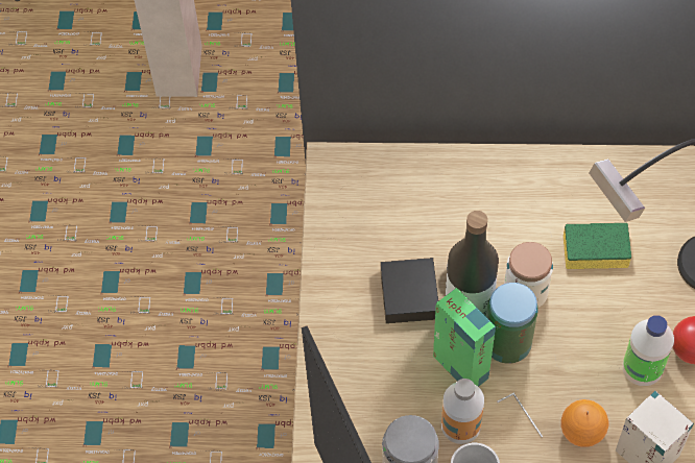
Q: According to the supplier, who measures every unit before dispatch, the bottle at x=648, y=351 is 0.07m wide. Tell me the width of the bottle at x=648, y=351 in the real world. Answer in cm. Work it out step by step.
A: Physical size = 7.0 cm, as given
Answer: 7.0 cm
